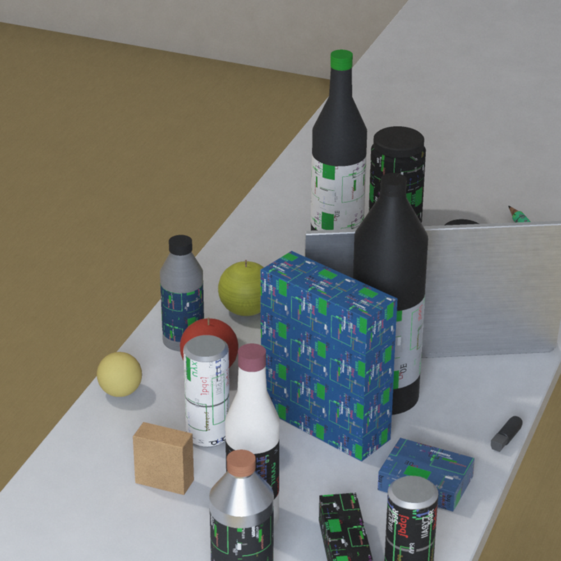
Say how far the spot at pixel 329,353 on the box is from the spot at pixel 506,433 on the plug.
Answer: 0.25 metres
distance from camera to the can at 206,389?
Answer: 2.02 metres
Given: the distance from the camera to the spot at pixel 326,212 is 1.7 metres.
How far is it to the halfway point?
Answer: 0.85 metres
